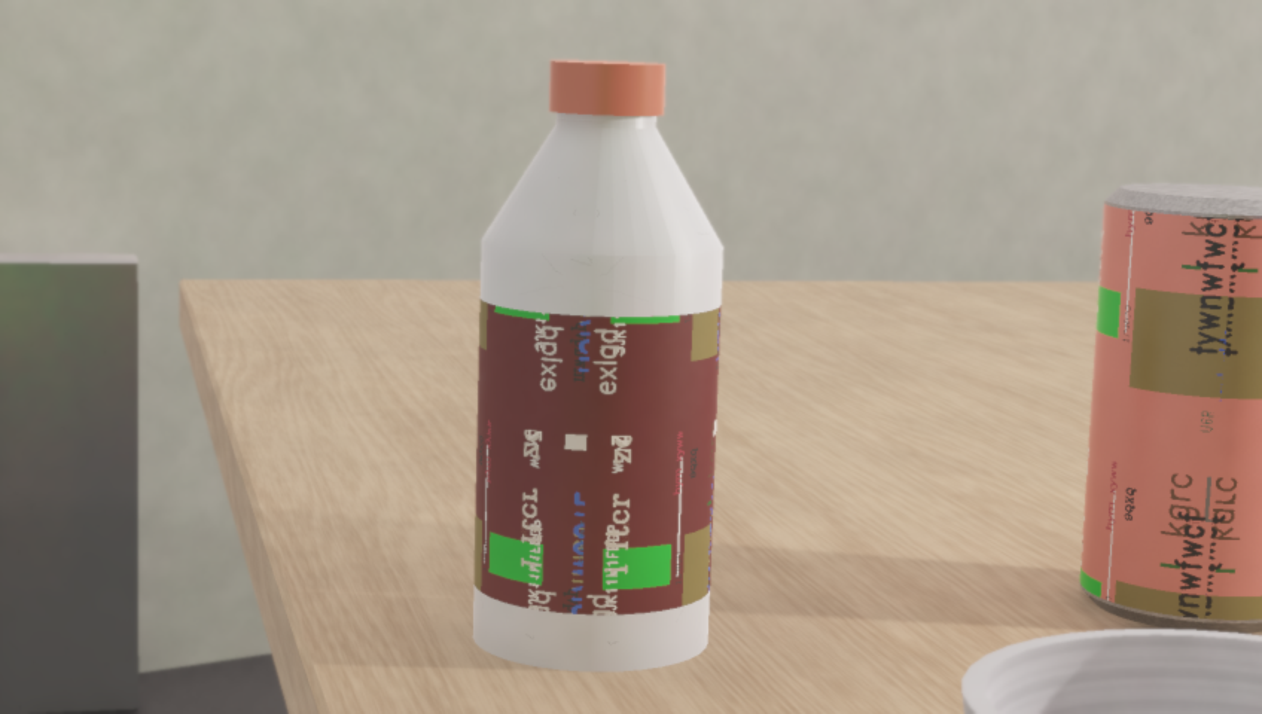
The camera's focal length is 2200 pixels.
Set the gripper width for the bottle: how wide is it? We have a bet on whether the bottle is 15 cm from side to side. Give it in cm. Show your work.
Distance from the camera ≈ 56.9 cm
Edge pixels: (478, 363), (717, 369)
Apparent size = sqrt((717 - 478)^2 + (369 - 363)^2) = 239 px
Physical size = distance from the camera * apparent size / focal length = 56.9 * 239 / 2200 = 6.2 cm
